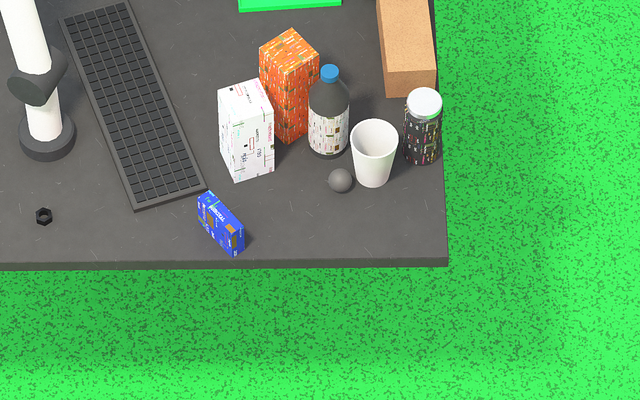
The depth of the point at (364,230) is 385 centimetres.
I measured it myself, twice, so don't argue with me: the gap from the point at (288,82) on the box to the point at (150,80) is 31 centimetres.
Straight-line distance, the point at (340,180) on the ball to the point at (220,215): 22 centimetres.
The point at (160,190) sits 383 centimetres from the camera.
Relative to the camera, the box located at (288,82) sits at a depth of 376 centimetres.
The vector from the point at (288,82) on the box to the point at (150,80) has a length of 31 centimetres.
